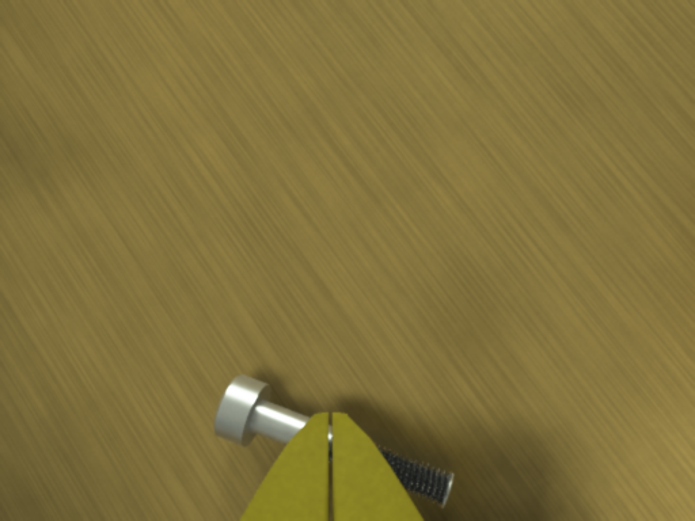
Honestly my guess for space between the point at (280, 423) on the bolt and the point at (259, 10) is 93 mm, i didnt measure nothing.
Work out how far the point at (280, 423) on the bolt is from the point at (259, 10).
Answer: 129 mm
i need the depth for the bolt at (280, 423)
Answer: 172 mm
